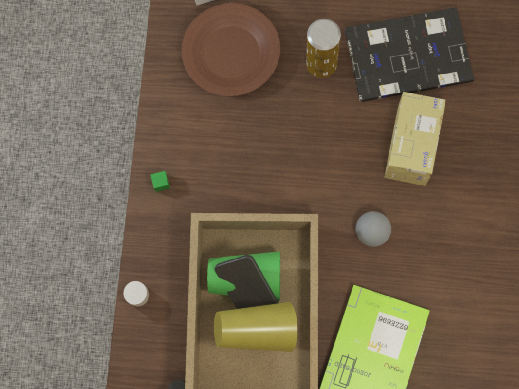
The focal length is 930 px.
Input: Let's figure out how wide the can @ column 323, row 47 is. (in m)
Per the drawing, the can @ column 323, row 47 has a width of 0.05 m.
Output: 0.05
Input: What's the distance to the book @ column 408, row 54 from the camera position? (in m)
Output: 1.55
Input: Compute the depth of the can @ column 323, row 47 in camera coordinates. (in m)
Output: 1.44
